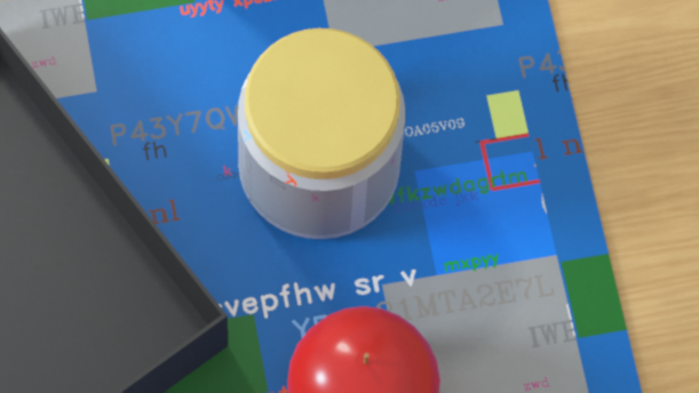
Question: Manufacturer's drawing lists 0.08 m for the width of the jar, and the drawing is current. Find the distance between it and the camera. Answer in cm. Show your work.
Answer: True size = 8.0 cm (given)
Opposite edges: (238, 133), (403, 133)
Apparent size = 403 - 238 = 165 px
Focal length ~ 3300 px
Depth = focal length * true size / apparent size = 3300 * 8.0 / 165 = 160.0 cm
